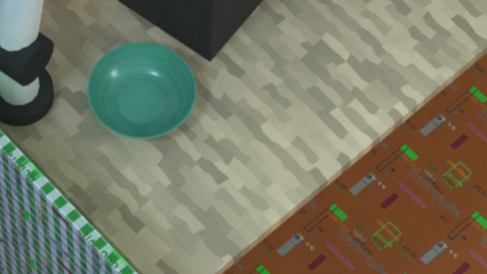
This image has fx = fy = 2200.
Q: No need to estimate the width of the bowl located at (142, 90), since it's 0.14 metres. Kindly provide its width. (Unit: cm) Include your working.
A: True span ≈ 14.0 cm (given)
So the width is 14.0 cm.
